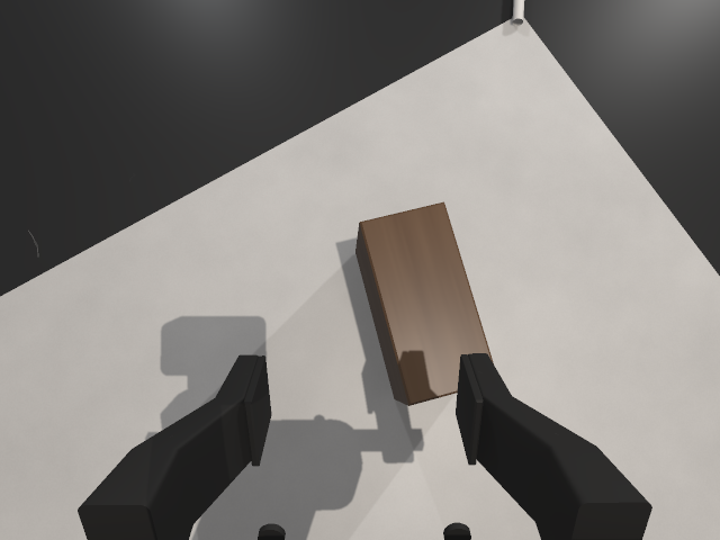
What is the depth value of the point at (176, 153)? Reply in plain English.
Roughly 27.5 cm from the viewpoint.
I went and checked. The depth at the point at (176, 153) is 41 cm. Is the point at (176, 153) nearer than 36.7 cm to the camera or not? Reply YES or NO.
NO.
